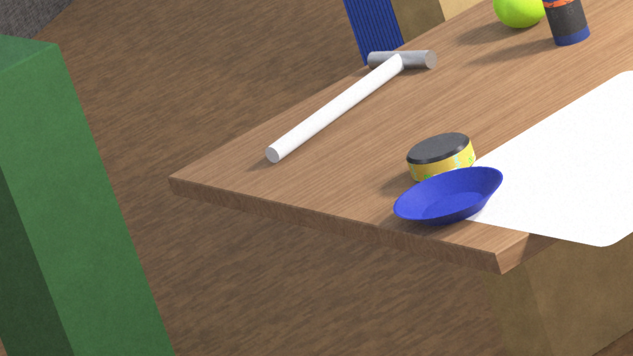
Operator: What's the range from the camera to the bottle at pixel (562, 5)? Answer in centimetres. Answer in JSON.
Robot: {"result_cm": 379}
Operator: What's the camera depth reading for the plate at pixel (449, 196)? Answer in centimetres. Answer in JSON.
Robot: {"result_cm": 344}
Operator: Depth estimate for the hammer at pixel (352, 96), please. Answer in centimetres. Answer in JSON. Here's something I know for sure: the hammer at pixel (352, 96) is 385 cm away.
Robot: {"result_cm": 385}
